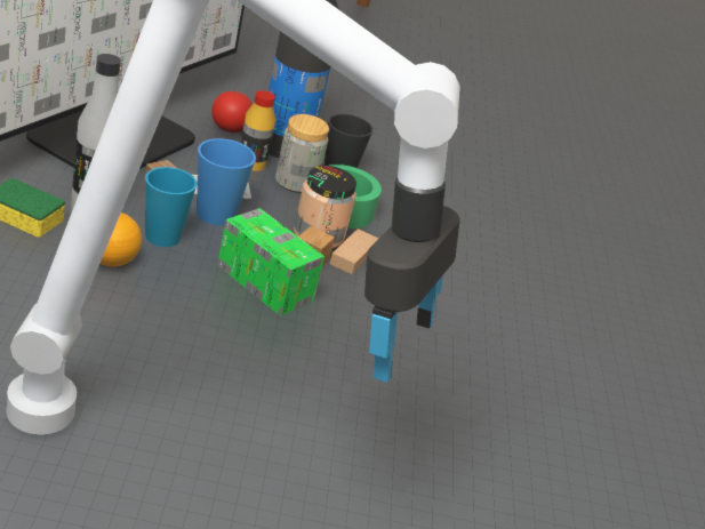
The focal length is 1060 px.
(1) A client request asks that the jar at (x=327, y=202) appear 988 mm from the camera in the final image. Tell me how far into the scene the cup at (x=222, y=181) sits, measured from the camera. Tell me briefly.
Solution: 1449 mm, roughly.
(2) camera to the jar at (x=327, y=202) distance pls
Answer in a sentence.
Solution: The camera is 1461 mm from the jar at (x=327, y=202).
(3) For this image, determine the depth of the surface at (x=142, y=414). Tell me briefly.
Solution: About 1164 mm.
